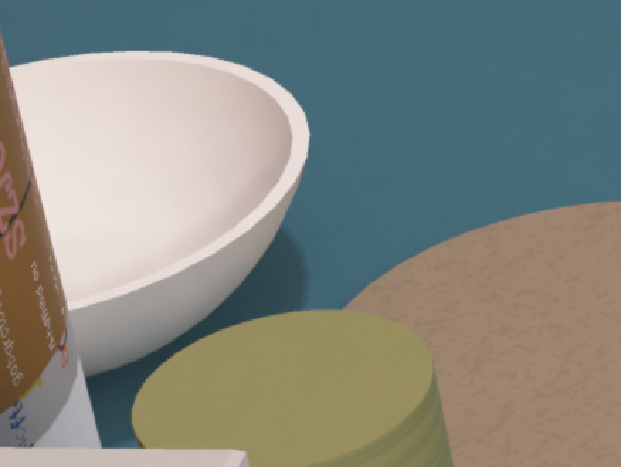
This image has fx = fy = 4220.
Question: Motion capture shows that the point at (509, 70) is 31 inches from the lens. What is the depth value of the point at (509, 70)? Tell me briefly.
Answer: Along the camera's viewing axis, the point at (509, 70) is 31 inches out.

